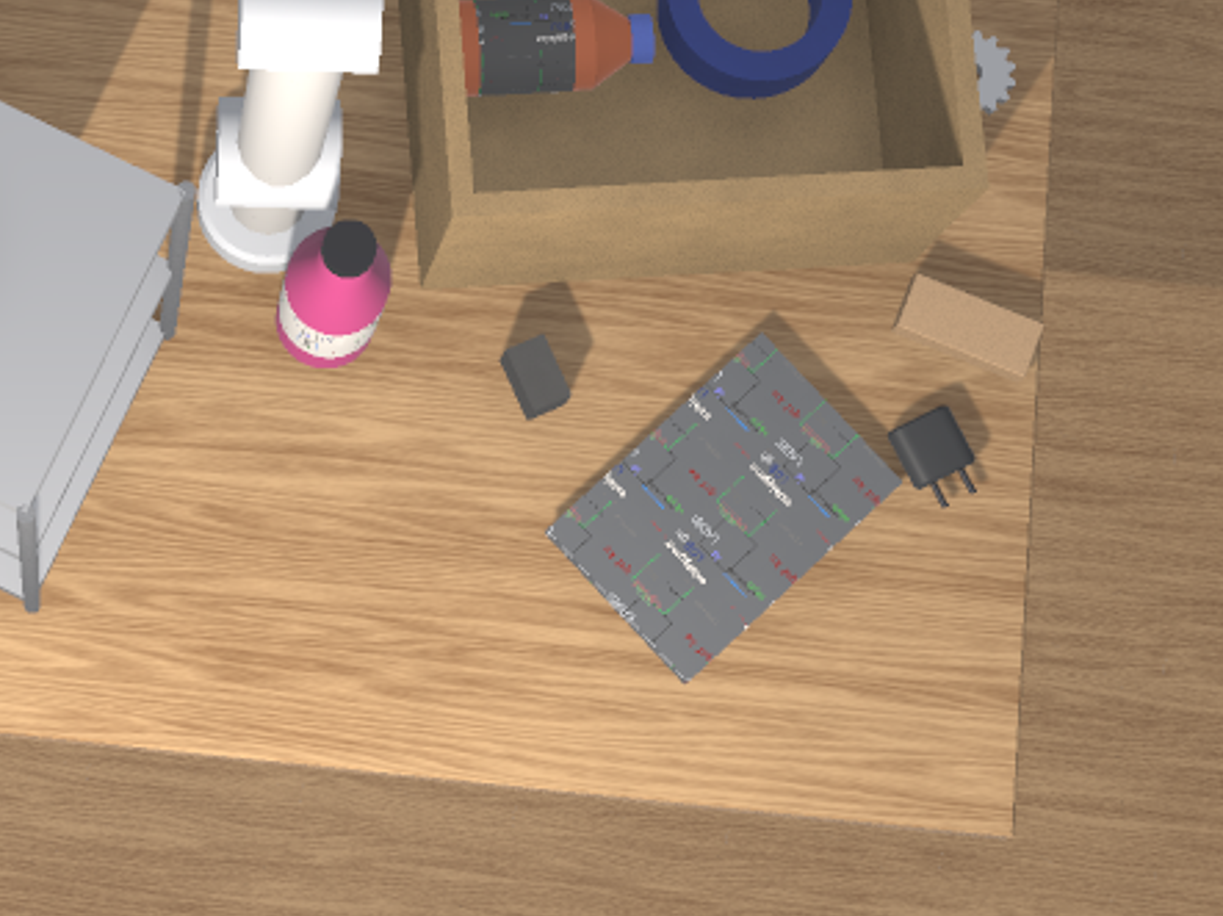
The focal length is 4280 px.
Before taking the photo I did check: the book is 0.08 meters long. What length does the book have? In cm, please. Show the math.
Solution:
Real span = 8.0 cm (as stated)
No estimate is needed, so the answer is 8.0 cm.
